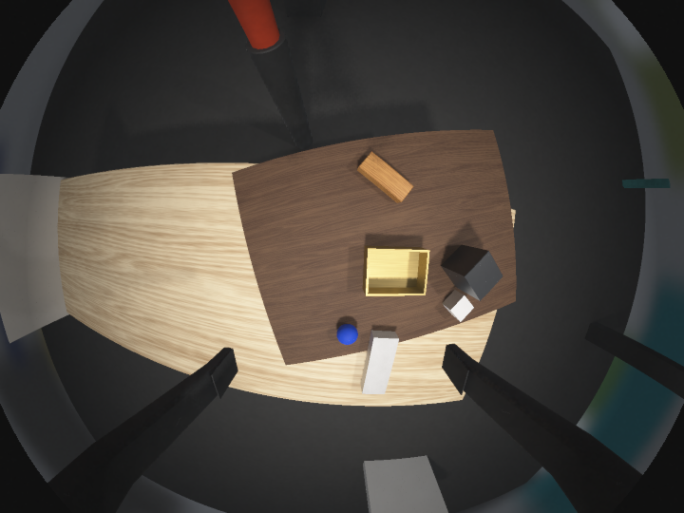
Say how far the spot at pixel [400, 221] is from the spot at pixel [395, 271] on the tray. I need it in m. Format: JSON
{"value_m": 0.09}

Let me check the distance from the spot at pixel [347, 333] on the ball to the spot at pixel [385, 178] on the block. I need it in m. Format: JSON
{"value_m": 0.276}

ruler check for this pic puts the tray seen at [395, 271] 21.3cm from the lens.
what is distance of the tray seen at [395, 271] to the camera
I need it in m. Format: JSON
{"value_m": 0.213}

